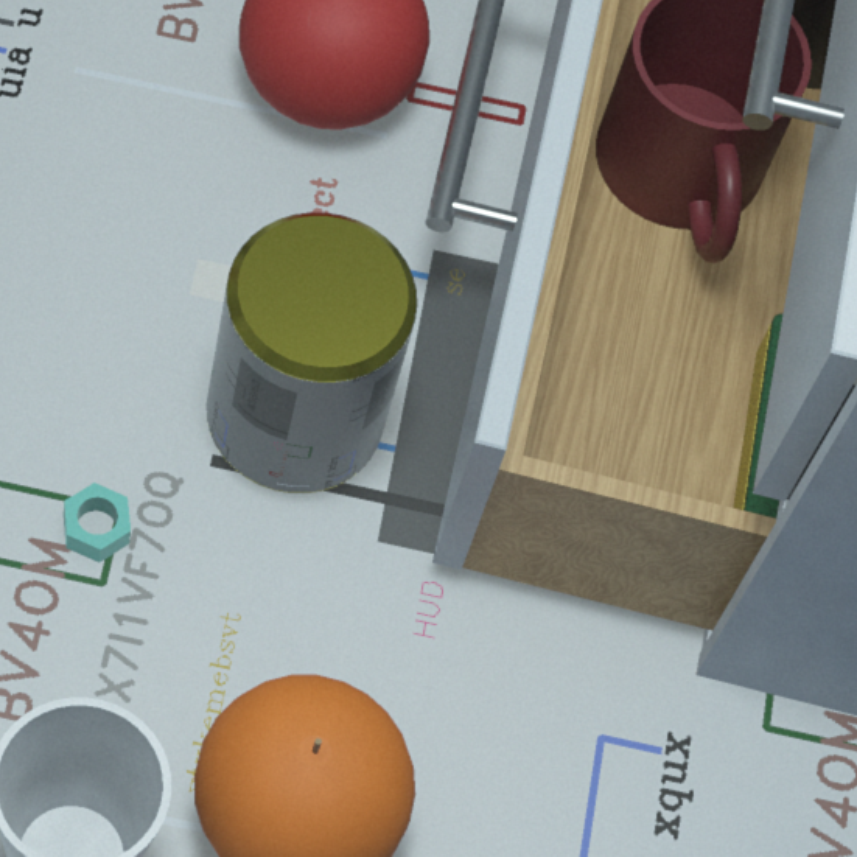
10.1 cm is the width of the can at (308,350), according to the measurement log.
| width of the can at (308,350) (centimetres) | 10.1 |
